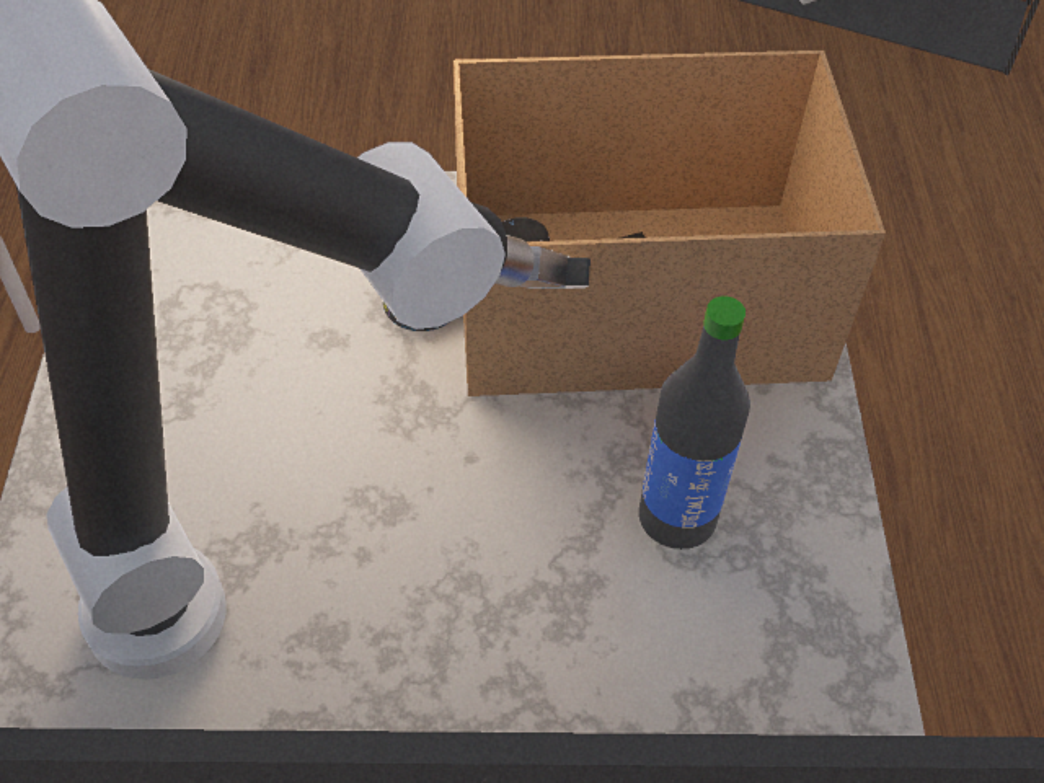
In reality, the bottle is 7.3 centimetres wide.
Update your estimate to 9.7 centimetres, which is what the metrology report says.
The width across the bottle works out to 9.7 centimetres.
